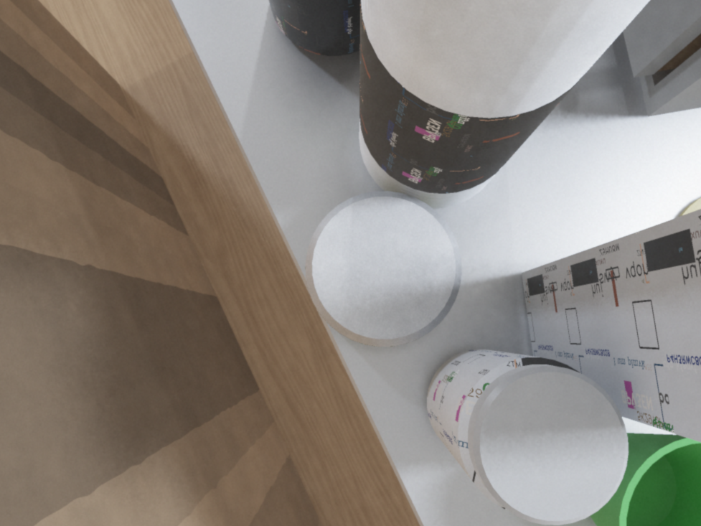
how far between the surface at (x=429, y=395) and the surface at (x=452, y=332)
About 4.1 centimeters
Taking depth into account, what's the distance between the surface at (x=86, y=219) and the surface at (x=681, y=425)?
About 61 centimeters
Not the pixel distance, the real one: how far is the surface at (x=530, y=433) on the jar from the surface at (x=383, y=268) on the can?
About 13 centimeters
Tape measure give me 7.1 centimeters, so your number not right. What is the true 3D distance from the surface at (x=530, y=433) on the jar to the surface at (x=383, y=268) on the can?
7.1 centimeters
